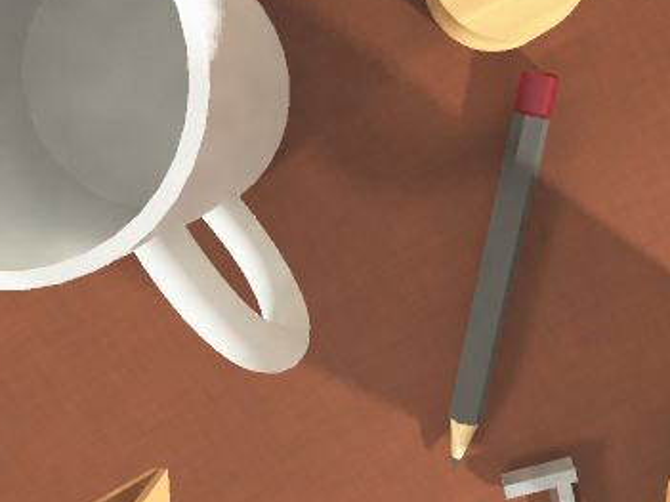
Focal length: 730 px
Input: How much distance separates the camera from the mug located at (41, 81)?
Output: ~0.2 m
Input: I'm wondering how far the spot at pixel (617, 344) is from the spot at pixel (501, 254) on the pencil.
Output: ~0.05 m
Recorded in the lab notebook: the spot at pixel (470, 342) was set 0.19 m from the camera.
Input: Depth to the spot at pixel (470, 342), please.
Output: 0.19 m
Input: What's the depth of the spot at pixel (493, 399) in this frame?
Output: ~0.2 m
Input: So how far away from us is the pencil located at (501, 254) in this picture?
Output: ~0.18 m
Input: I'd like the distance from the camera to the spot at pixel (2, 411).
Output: ~0.21 m
